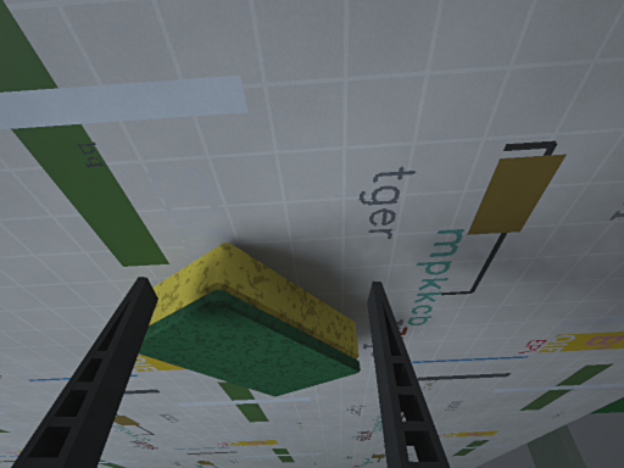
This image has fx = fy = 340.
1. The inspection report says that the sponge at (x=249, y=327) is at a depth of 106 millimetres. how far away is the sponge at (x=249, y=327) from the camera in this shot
Along the camera's viewing axis, the sponge at (x=249, y=327) is 106 millimetres out.
